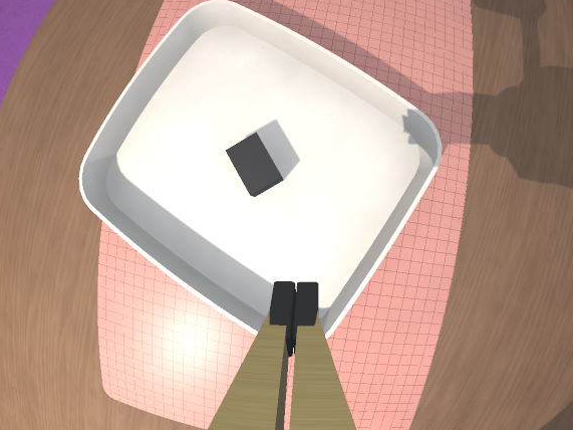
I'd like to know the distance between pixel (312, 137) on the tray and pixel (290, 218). 7.4 cm.
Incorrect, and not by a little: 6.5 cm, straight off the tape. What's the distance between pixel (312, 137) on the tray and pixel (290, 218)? 6.5 cm.
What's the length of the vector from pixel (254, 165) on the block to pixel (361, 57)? 13.2 cm.
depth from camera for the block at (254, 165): 21.1 cm.
